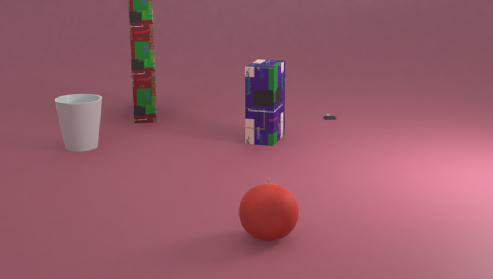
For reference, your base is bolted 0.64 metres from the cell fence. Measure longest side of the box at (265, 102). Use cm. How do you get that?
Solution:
Distance from the camera ≈ 149.6 cm
Edge pixels: (265, 60), (265, 145)
Size in the image = 145 - 60 = 85 px
Focal length ≈ 740 px
Real size = distance from the camera * size in the image / focal length = 149.6 * 85 / 740 = 17.2 cm
